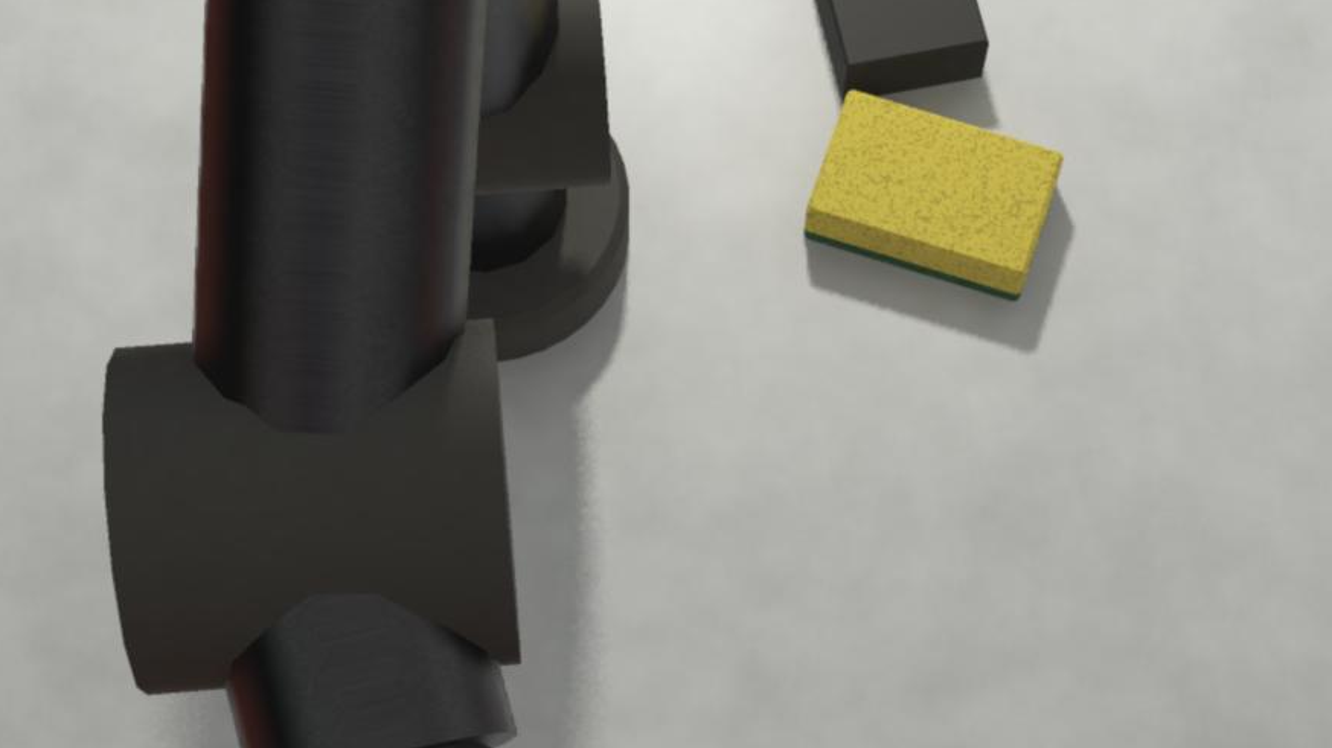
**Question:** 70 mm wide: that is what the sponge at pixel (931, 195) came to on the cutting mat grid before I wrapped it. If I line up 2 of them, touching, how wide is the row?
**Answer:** 140 mm

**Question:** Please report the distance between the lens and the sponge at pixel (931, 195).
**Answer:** Approx. 1327 mm

